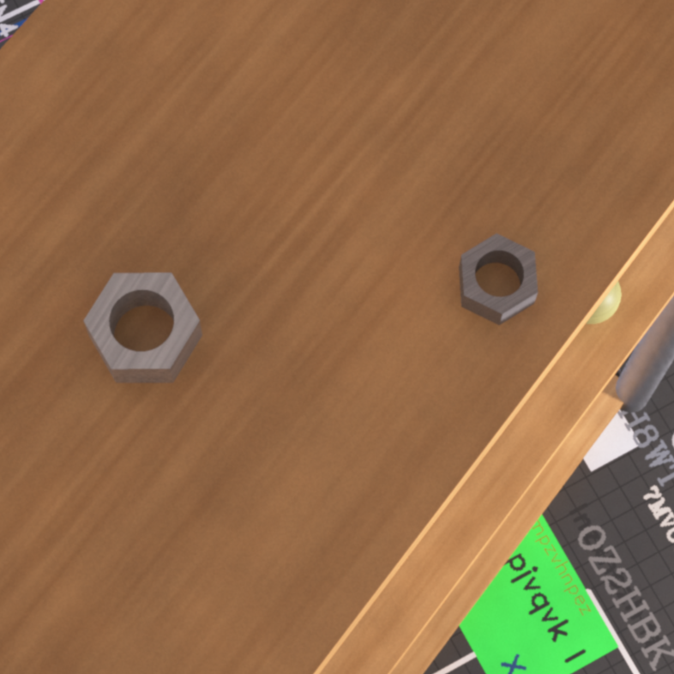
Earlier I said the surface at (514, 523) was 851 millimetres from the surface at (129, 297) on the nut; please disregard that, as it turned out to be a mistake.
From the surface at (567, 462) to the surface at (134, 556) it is 662 millimetres.
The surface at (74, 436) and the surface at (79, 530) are 25 millimetres apart.
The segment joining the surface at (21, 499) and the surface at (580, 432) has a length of 674 millimetres.
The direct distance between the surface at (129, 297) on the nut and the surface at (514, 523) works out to 645 millimetres.
